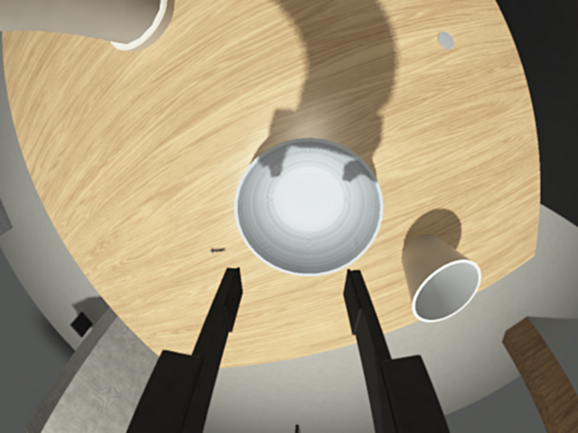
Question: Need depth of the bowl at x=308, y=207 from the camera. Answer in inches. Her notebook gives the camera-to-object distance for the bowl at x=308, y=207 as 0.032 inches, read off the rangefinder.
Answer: 0.032 inches can't be right. It looks like about 10 inches.

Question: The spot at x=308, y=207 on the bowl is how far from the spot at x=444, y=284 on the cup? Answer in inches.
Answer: Estimated: 7.9 inches.

